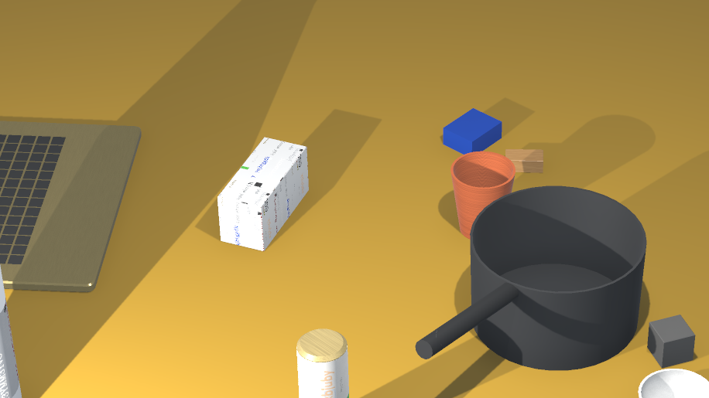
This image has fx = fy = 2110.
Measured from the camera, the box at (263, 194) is 252 centimetres away.
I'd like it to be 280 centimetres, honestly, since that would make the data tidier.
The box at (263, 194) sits 252 centimetres from the camera.
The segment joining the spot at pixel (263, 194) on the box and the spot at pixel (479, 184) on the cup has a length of 27 centimetres.
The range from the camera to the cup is 258 centimetres.
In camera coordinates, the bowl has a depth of 235 centimetres.
